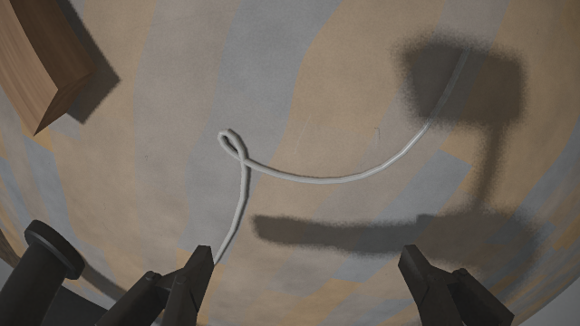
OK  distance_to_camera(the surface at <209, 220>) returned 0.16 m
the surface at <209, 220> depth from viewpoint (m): 0.16
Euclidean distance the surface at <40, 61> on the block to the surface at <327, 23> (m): 0.13
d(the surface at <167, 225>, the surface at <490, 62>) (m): 0.22
